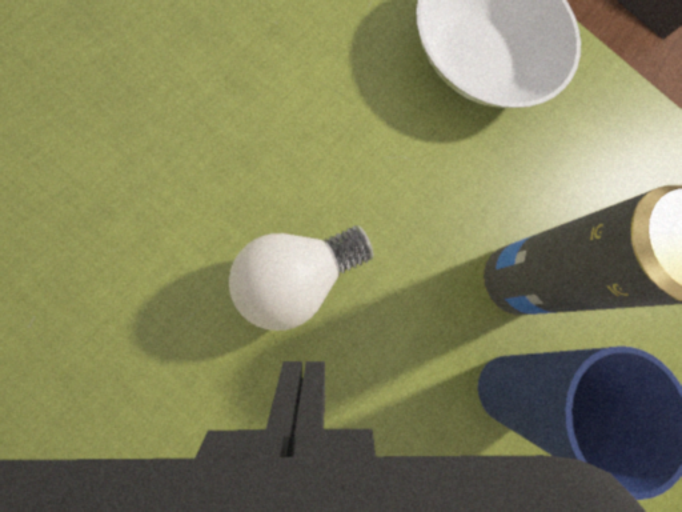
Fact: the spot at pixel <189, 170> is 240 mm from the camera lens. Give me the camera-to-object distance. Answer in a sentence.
The depth at the spot at pixel <189, 170> is 240 mm.
